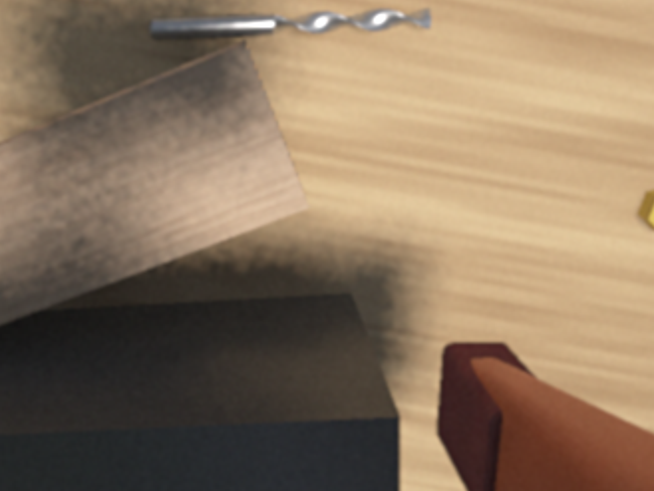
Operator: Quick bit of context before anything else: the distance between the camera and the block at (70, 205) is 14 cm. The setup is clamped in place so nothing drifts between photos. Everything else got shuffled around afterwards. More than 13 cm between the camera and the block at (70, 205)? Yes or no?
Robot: Yes
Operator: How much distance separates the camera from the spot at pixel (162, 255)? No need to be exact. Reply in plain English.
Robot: Relative to the camera, the spot at pixel (162, 255) sits at a depth of 15 cm.
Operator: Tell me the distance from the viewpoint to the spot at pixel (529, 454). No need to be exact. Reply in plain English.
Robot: The scene depth at the spot at pixel (529, 454) is 9 cm.
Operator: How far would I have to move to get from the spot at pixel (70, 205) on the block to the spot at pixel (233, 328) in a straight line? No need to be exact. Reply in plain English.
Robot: From the spot at pixel (70, 205) on the block to the spot at pixel (233, 328) it is 5 cm.
